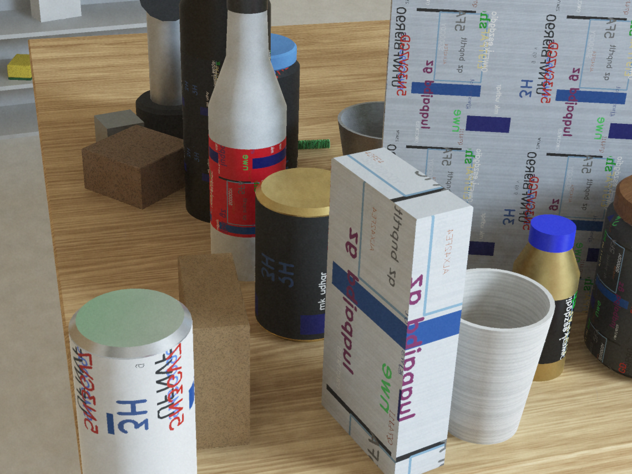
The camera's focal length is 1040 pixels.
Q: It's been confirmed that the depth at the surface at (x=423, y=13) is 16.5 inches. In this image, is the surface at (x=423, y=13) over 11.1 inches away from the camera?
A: Yes
